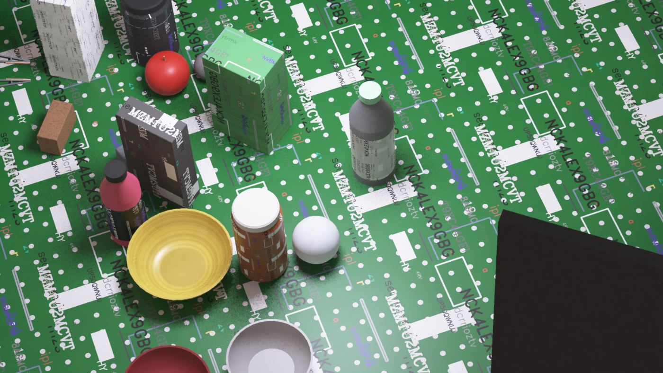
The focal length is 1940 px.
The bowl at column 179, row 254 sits 2.71 m from the camera.
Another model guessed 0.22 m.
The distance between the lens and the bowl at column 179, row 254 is 2.71 m.
